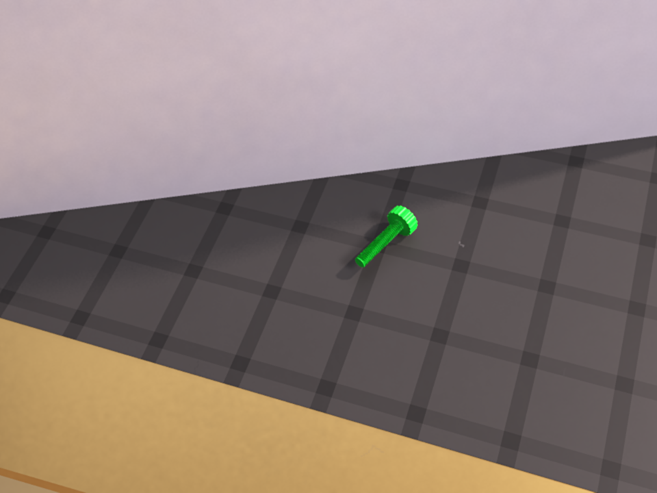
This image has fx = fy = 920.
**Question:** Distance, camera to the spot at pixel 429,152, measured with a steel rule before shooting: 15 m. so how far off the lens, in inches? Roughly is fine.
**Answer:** That 15 m doesn't fit this picture. I'd estimate 15 in.

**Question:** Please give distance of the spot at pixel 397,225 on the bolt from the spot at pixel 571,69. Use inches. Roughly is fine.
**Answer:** 4 in.

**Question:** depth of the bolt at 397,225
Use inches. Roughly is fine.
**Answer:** 14 in.

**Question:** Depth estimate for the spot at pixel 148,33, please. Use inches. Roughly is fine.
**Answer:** 13 in.

